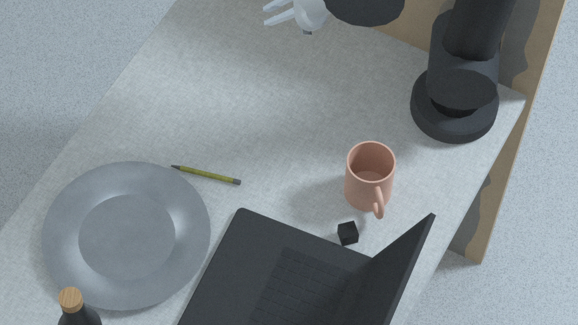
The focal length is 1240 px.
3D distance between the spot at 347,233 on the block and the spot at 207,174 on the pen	0.25 m.
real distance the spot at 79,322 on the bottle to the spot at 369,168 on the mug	0.56 m.
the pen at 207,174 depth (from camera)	1.96 m.
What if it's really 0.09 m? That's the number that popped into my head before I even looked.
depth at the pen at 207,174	1.96 m.
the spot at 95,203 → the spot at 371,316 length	0.5 m.
